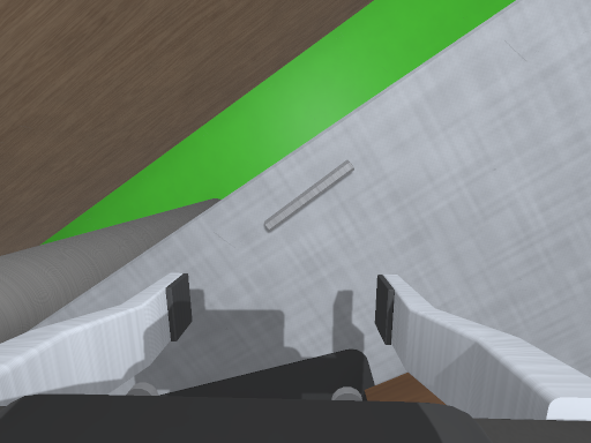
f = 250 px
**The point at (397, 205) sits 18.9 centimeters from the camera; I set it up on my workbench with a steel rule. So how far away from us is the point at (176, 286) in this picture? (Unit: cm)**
It's 12.3 centimetres away.

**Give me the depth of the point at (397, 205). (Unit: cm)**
No need to estimate: it's 18.9 centimetres.

